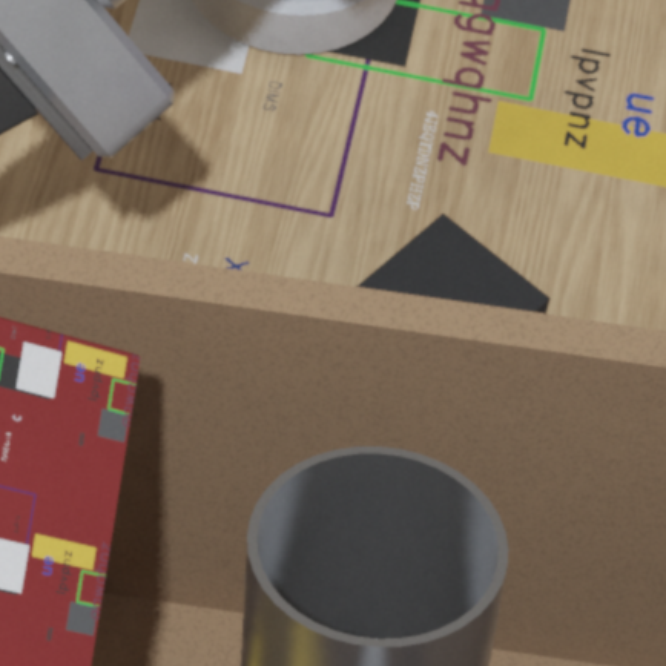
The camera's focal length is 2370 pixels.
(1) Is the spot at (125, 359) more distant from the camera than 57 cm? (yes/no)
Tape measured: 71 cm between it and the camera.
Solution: Yes
